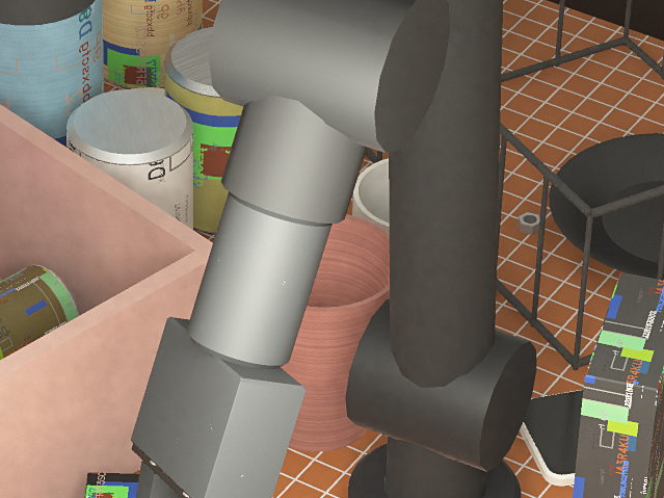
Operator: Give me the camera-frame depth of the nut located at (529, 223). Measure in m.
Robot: 1.94 metres.
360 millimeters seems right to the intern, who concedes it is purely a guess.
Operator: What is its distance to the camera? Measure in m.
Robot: 1.94 metres.
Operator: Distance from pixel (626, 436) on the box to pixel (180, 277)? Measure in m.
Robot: 0.27 metres.
